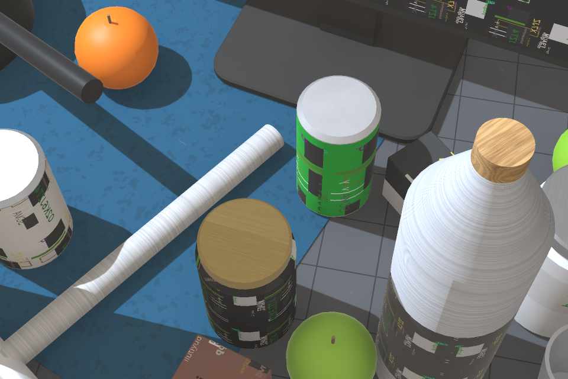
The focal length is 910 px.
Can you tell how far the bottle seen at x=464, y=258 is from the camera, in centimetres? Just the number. 49.8
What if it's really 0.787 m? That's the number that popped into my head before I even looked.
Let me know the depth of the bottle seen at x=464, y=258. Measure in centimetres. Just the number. 49.8
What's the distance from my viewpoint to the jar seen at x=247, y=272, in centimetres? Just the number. 62.6
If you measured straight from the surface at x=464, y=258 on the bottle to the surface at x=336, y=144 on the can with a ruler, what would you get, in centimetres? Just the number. 21.4
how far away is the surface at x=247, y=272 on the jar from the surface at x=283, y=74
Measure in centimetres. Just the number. 28.9
